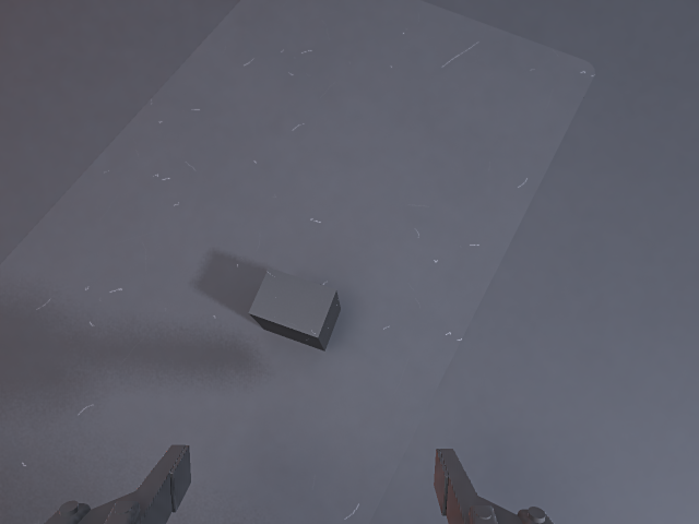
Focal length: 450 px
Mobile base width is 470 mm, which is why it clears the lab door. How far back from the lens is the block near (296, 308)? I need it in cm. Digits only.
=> 22.6
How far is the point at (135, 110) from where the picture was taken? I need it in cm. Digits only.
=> 32.4
